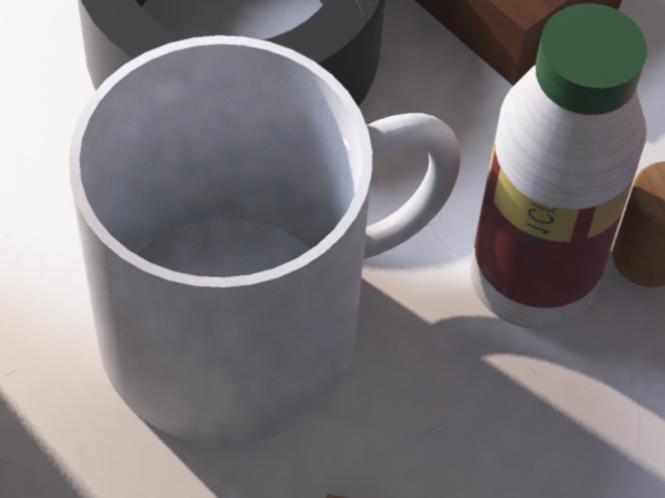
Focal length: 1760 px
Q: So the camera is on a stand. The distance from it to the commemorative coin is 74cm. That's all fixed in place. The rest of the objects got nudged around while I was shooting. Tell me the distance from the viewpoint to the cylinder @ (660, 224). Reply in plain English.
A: The camera is 56.7cm from the cylinder @ (660, 224).
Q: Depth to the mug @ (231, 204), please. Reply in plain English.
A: Its depth is about 59.7cm.
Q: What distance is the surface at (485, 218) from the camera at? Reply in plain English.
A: The surface at (485, 218) sits about 56.4cm away.
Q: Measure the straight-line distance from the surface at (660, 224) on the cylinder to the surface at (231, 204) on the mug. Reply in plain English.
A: I'd say 14.4cm.
